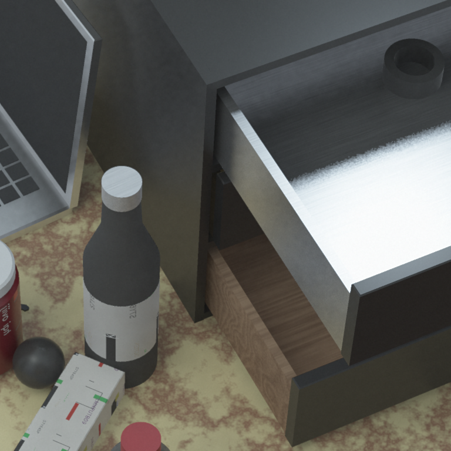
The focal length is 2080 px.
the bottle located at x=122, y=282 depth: 5.2ft
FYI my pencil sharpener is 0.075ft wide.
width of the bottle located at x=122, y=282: 0.2ft
